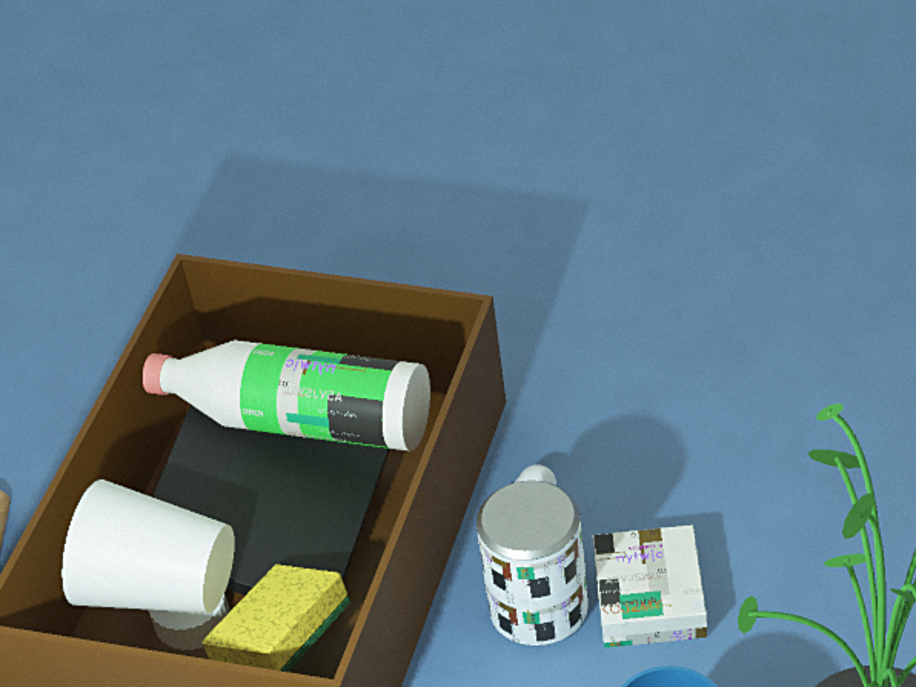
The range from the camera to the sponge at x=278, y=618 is 143 centimeters.
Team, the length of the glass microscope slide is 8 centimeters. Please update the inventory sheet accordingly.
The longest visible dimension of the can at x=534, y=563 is 12 centimeters.
